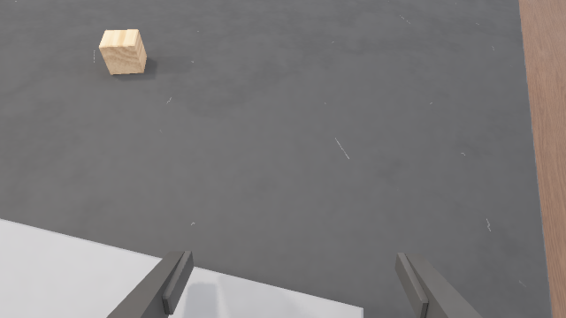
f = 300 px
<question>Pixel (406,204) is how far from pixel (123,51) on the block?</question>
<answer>0.231 m</answer>
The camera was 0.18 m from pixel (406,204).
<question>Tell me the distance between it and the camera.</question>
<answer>0.18 m</answer>
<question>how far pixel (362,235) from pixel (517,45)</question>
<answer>0.302 m</answer>
